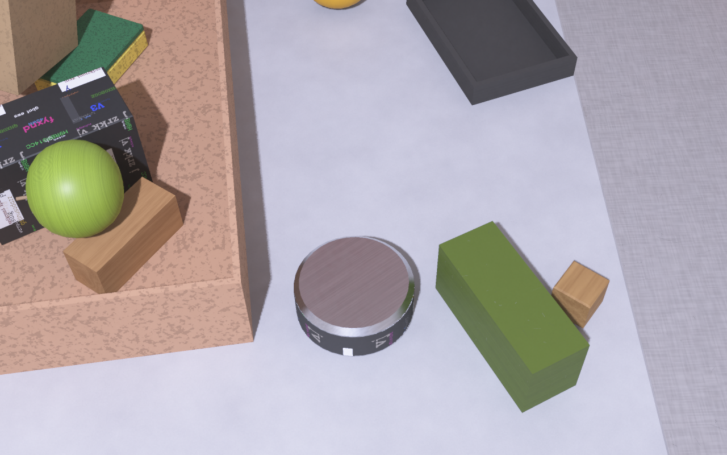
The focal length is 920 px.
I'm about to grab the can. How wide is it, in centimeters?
8.3
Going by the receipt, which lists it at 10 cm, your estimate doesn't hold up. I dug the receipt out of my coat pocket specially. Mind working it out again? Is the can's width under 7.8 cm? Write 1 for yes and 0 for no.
0
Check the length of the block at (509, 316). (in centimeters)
15.3
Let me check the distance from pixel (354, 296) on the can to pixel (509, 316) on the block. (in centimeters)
13.1
